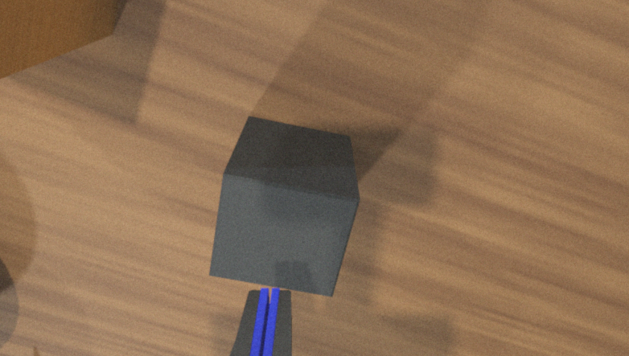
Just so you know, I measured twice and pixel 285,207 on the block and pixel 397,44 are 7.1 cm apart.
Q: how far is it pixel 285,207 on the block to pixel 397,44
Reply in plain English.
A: From pixel 285,207 on the block to pixel 397,44 it is 7.1 cm.
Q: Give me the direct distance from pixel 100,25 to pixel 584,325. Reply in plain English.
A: As the crow flies, pixel 100,25 to pixel 584,325 is 22.8 cm.
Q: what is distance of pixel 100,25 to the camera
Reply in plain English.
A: Relative to the camera, pixel 100,25 sits at a depth of 14.6 cm.
